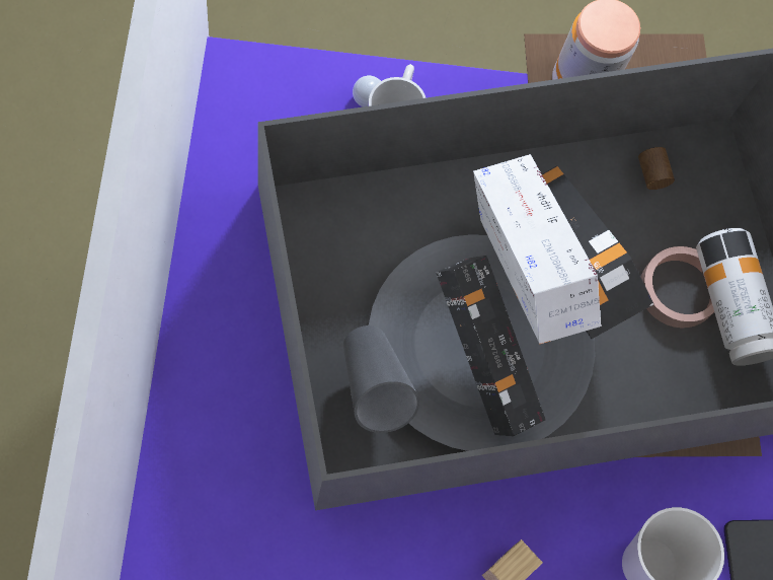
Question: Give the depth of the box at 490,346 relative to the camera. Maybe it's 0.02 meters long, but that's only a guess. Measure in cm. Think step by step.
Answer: Actual size ≈ 19.9 cm
Endpoints: (460, 262), (522, 431)
Apparent size = sqrt((522 - 460)^2 + (431 - 262)^2) = 180 px
Focal length ≈ 1300 px
Depth = focal length * actual size / apparent size = 1300 * 19.9 / 180 = 143.7 cm
